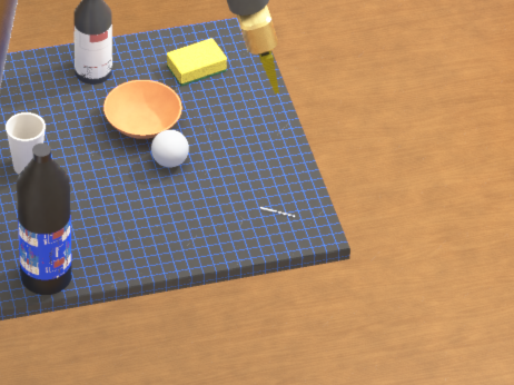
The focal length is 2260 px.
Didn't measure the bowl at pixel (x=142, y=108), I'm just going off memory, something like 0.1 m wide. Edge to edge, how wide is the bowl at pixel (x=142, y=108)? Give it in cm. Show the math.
Depth ≈ 410.9 cm
Edge pixels: (105, 109), (180, 109)
Span in pixels = 180 - 105 = 75 px
Actual span = depth · span in pixels / focal length = 410.9 · 75 / 2260 = 13.6 cm
